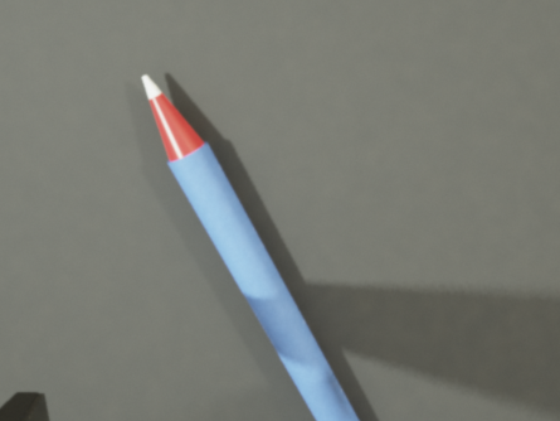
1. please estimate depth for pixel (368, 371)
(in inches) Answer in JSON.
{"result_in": 5}
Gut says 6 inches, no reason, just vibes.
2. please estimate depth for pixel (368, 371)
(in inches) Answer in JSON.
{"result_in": 5}
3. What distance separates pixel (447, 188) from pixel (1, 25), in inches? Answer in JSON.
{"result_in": 3}
